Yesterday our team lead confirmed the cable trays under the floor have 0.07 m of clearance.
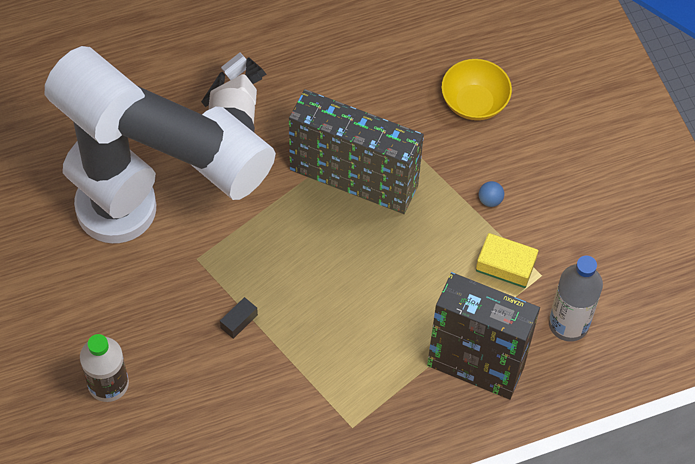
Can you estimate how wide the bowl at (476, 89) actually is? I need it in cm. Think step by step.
Distance: about 290.8 cm
Edge pixels: (445, 74), (506, 104)
Size in the image = sqrt((506 - 445)^2 + (104 - 74)^2) = 68 px
Focal length: about 1700 px
True size = distance * size in the image / focal length = 290.8 * 68 / 1700 = 11.6 cm
